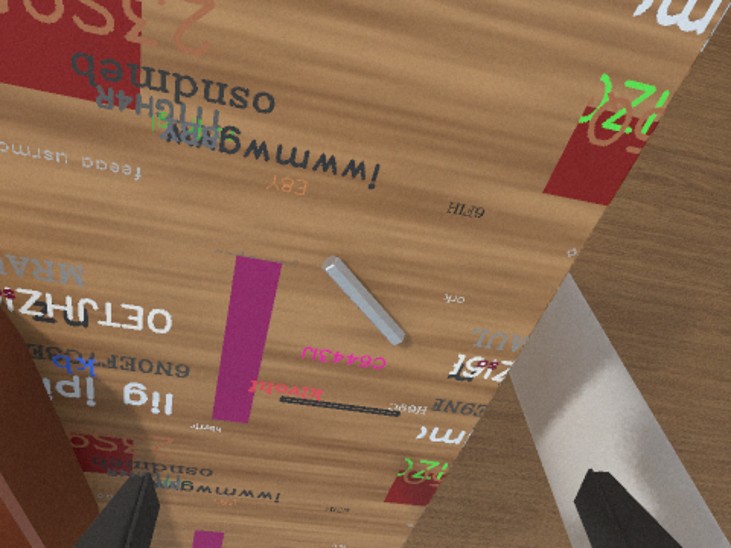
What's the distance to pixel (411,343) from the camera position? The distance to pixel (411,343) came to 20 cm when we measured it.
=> 20 cm
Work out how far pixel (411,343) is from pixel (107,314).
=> roughly 10 cm
